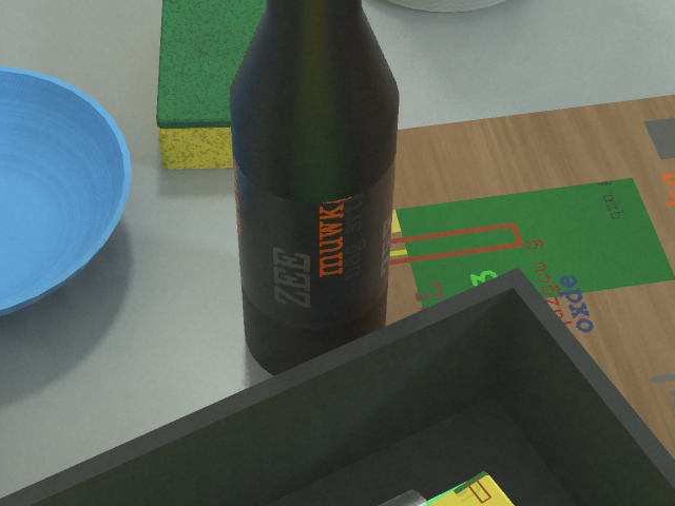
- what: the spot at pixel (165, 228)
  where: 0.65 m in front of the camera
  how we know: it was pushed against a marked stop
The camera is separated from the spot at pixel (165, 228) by 0.65 m.
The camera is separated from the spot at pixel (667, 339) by 0.61 m.
